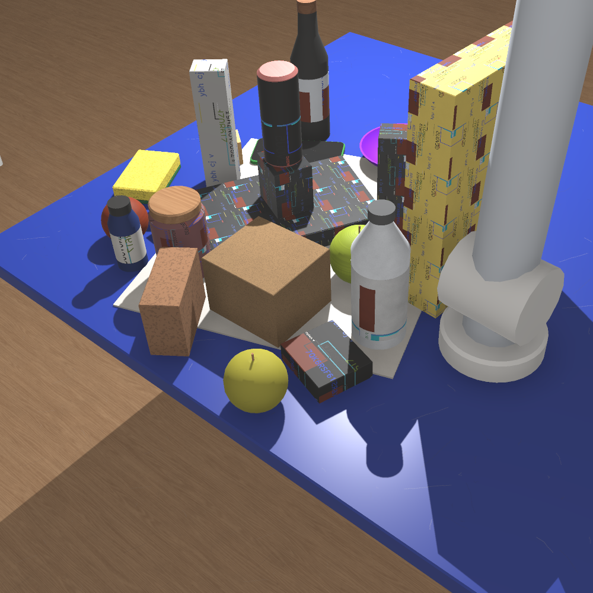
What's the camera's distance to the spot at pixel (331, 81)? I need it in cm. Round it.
149 cm.
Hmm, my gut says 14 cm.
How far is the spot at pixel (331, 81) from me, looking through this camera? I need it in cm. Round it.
149 cm.
